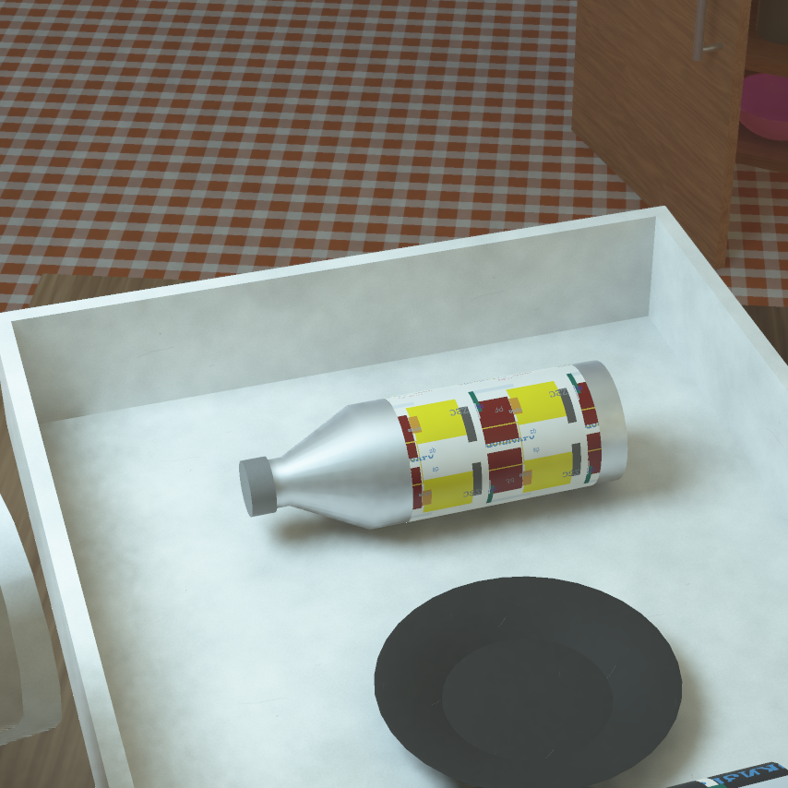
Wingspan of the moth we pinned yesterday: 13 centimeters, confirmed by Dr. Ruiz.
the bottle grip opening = 6.6 centimeters.
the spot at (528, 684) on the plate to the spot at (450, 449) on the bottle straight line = 13.6 centimeters.
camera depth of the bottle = 108 centimeters.
